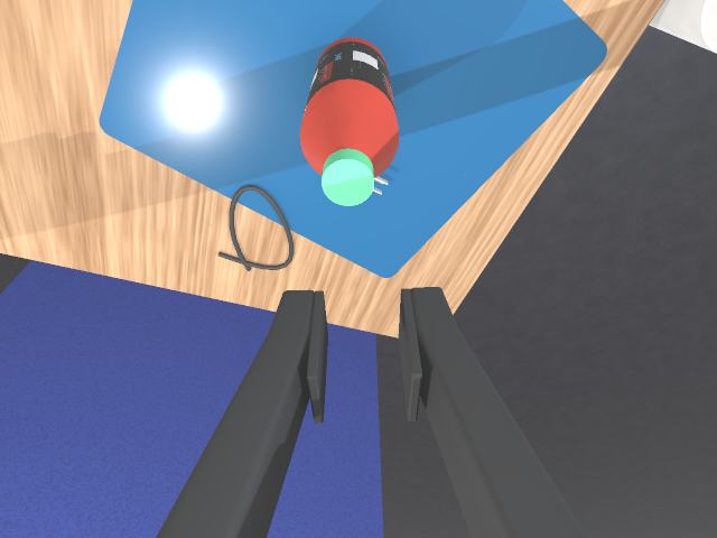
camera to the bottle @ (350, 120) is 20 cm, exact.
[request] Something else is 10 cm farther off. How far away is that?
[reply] 30 cm
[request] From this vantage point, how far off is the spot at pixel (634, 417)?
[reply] 177 cm
